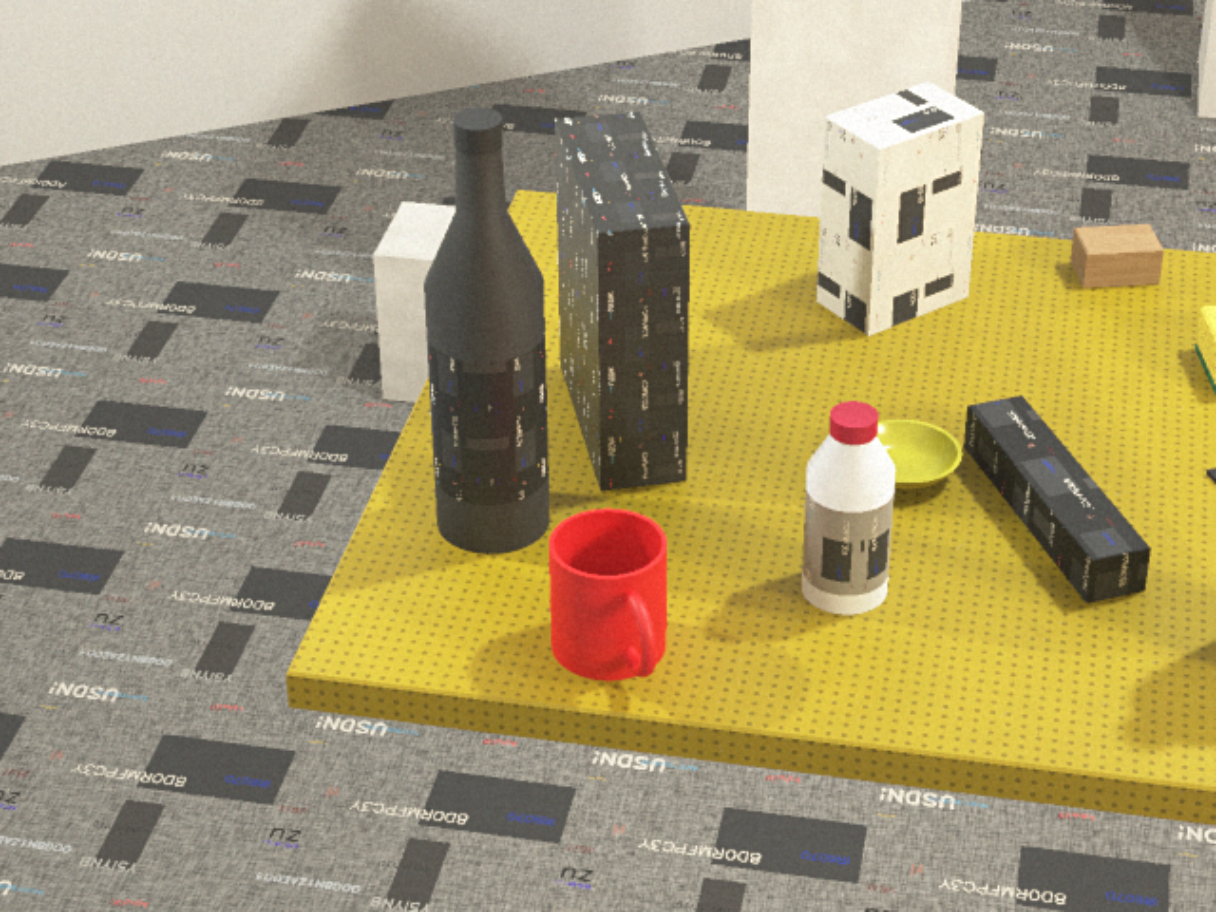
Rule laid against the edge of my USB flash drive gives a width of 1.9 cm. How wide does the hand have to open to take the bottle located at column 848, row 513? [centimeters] 5 cm
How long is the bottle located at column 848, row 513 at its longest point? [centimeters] 14 cm
